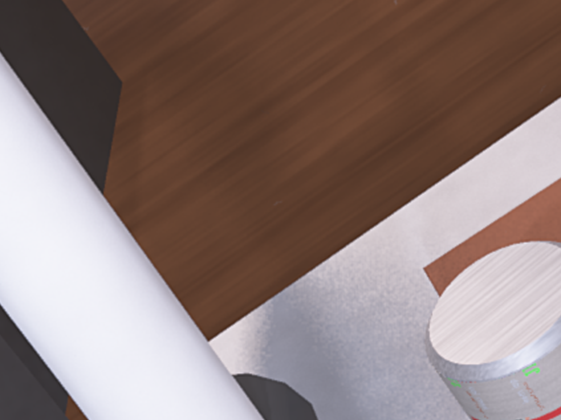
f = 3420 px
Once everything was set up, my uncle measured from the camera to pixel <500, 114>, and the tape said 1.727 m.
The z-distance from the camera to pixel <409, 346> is 1.42 m.
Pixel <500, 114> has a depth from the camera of 1.727 m.
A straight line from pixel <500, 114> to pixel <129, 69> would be 0.2 m long.
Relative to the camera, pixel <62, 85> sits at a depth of 1.419 m.
